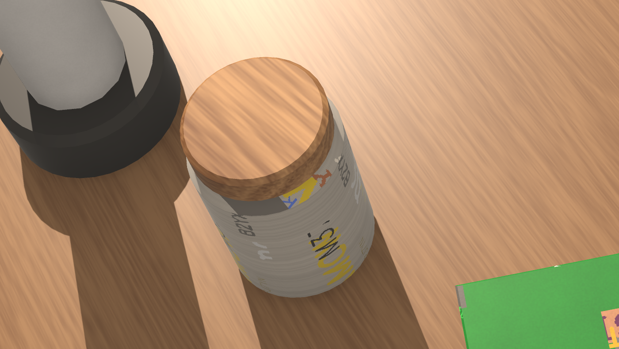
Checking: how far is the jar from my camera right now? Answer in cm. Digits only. 54.5
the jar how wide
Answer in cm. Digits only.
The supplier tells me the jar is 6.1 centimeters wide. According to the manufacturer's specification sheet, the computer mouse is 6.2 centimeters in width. 6.1
